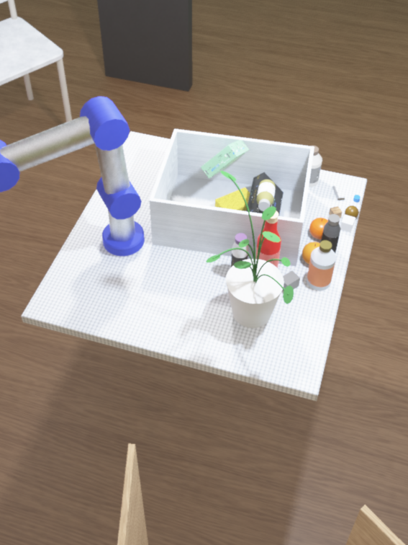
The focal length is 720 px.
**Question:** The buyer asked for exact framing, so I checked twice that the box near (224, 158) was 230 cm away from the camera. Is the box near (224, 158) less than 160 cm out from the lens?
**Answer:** nope

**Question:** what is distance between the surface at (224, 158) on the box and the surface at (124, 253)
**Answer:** 46 cm

